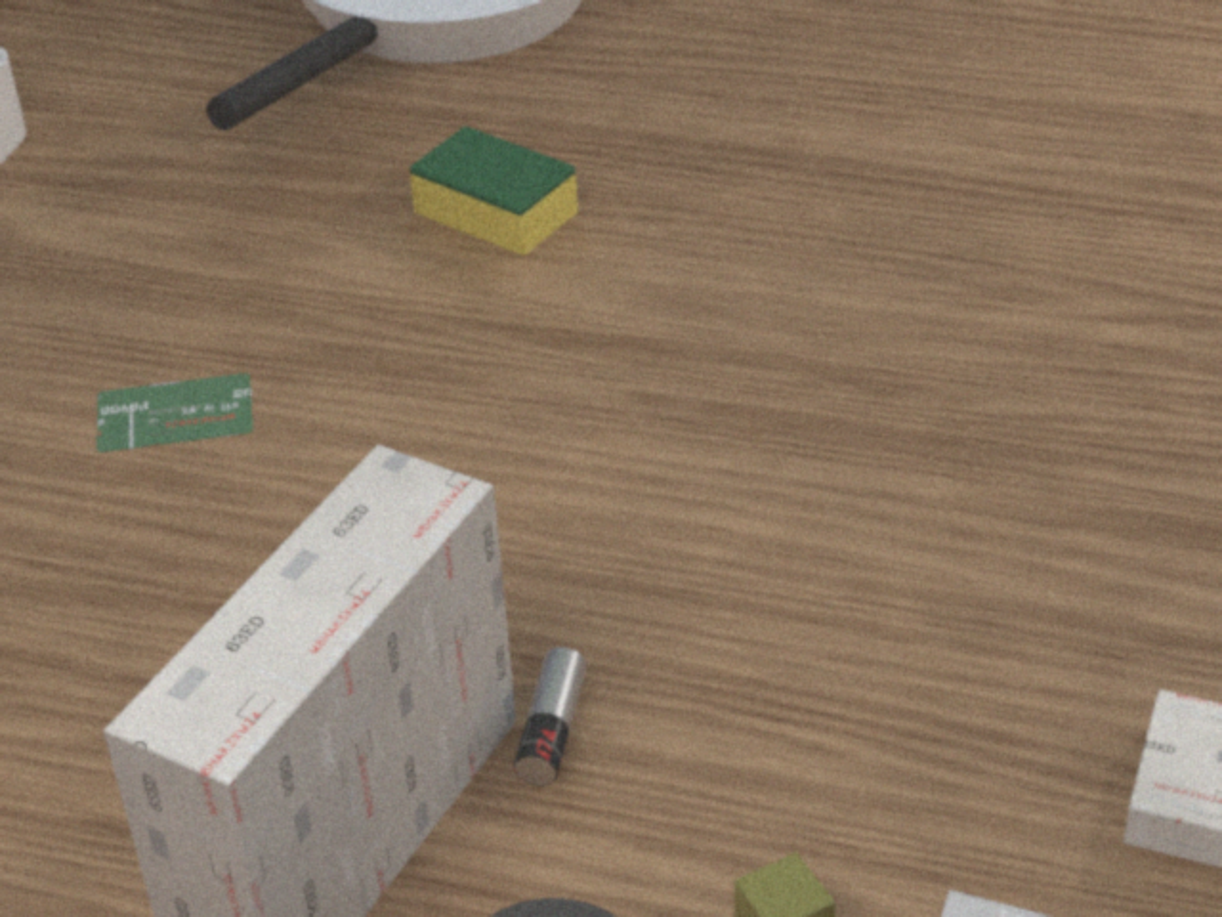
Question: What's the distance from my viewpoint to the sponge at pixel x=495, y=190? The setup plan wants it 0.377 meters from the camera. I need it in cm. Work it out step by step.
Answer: Real size ≈ 9.7 cm
Opposite edges: (419, 159), (567, 217)
Apparent size = √((567 - 419)² + (217 - 159)²) = 159 px
Focal length ≈ 2240 px
Distance from the camera = focal length × real size / apparent size = 2240 × 9.7 / 159 = 136.7 cm
